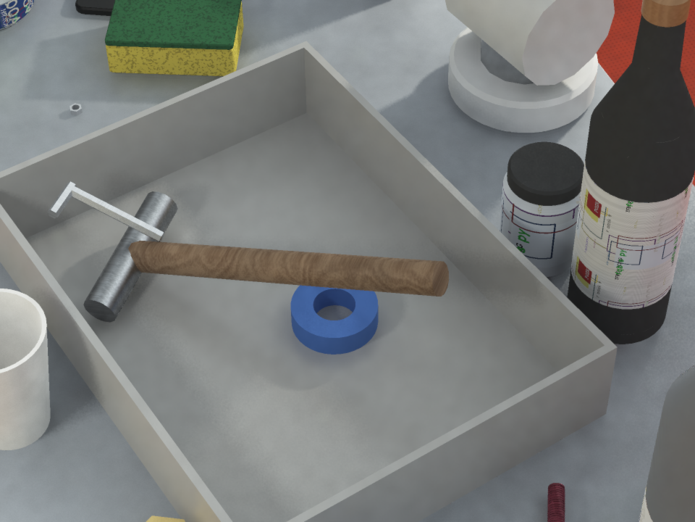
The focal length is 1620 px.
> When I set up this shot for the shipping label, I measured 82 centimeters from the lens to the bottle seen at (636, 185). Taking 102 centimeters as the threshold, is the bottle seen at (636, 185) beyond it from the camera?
nope
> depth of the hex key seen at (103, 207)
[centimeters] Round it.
The camera is 92 centimeters from the hex key seen at (103, 207).
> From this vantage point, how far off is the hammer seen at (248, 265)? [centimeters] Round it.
88 centimeters.
